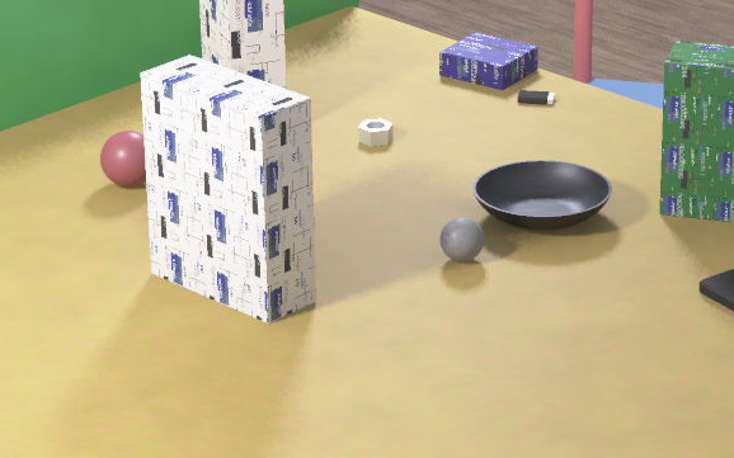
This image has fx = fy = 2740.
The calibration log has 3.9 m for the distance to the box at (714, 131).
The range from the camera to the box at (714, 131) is 3.9 m.
